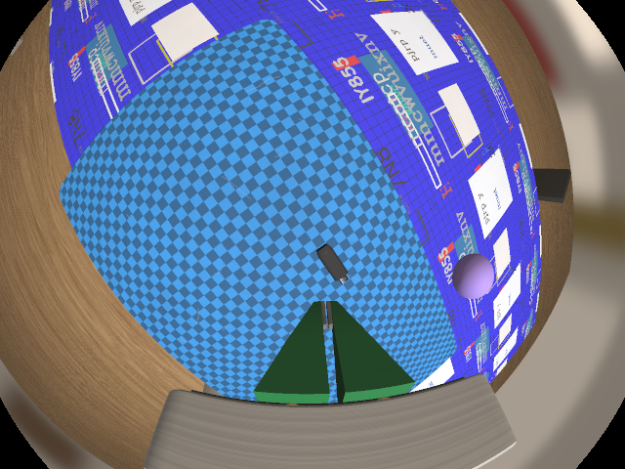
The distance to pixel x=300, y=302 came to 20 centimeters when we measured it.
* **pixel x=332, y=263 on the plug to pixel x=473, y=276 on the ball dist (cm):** 17
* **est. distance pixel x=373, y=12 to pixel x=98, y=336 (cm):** 164
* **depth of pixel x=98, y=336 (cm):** 72
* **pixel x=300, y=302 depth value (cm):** 20
